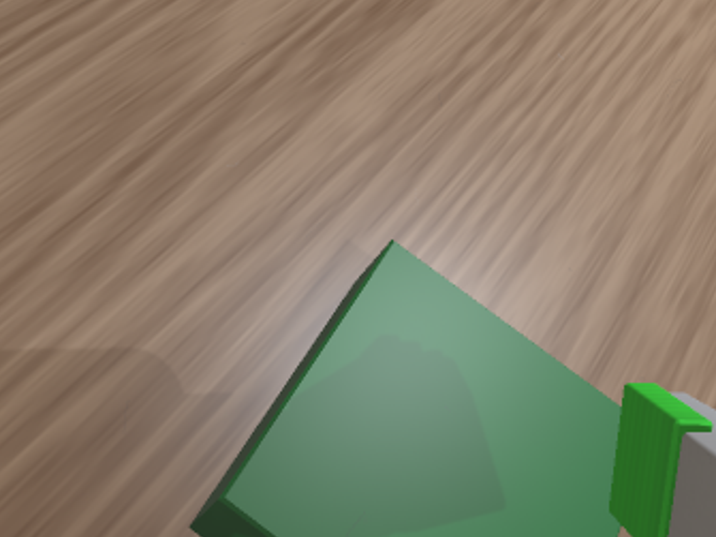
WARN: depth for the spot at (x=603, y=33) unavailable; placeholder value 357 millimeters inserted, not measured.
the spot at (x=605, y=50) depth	346 millimeters.
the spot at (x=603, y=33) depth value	351 millimeters.
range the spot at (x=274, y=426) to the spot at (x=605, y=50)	231 millimeters.
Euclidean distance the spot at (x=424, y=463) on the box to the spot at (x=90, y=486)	72 millimeters.
